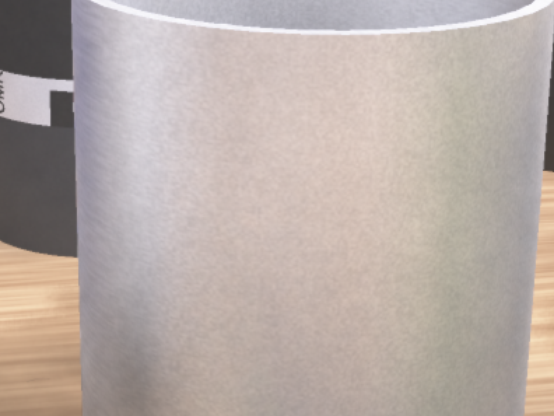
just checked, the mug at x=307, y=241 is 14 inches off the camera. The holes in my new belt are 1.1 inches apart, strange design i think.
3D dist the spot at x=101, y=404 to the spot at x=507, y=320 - 4.2 inches.
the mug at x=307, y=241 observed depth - 14 inches.
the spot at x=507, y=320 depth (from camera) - 15.3 inches.
